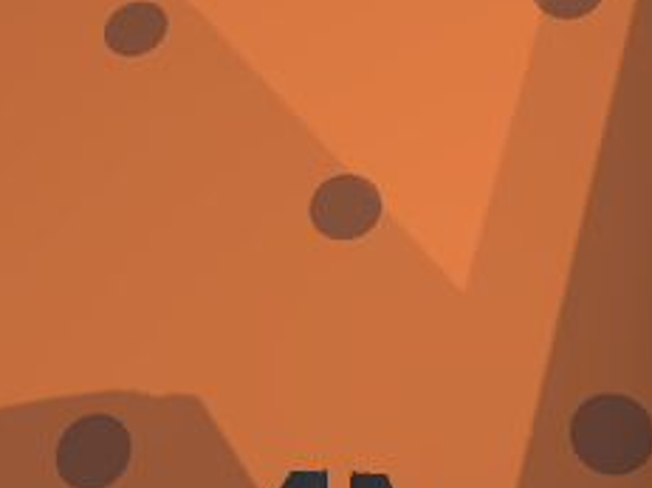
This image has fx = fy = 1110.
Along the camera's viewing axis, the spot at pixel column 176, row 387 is 16.4 centimetres out.
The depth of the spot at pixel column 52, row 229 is 17.8 centimetres.
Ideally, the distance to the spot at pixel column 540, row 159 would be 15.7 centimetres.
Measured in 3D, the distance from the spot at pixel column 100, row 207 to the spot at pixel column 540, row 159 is 7 centimetres.
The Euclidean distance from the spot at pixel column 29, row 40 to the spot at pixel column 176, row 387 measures 7.1 centimetres.
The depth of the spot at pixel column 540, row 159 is 16.9 centimetres.
